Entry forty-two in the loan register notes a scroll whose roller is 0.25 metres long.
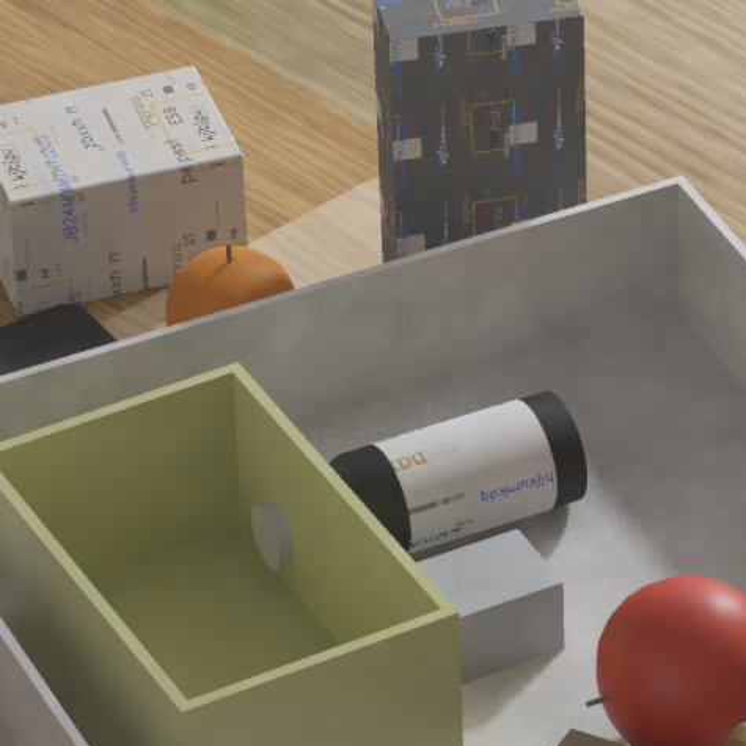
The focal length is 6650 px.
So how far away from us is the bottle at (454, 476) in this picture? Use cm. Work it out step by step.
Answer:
Real size ≈ 10.1 cm
Opposite edges: (366, 506), (579, 439)
Apparent size = √((579 − 366)² + (506 − 439)²) = 223 px
Depth = focal length × real size ÷ apparent size = 6650 × 10.1 ÷ 223 = 301.2 cm
